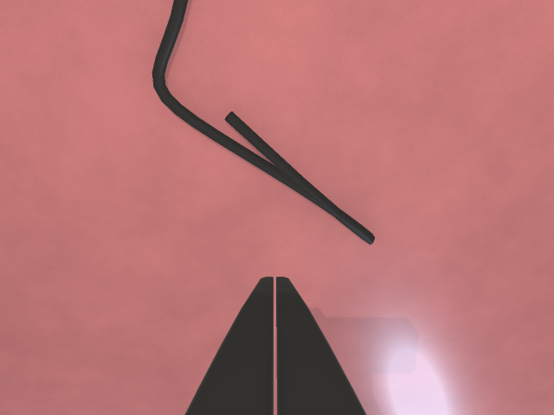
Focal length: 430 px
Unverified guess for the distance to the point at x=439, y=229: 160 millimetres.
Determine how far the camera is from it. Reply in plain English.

Maybe 294 millimetres.

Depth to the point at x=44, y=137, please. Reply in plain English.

Looks like 250 millimetres.

